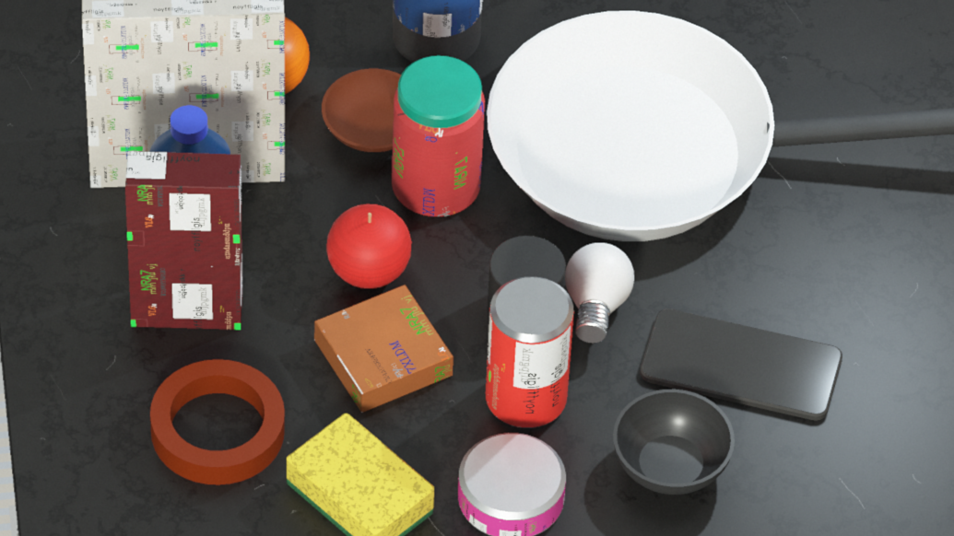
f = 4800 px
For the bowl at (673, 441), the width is 0.1 m.
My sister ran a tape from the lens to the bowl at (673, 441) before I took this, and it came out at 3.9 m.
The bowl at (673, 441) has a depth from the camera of 3.9 m.
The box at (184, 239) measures 0.09 m across.
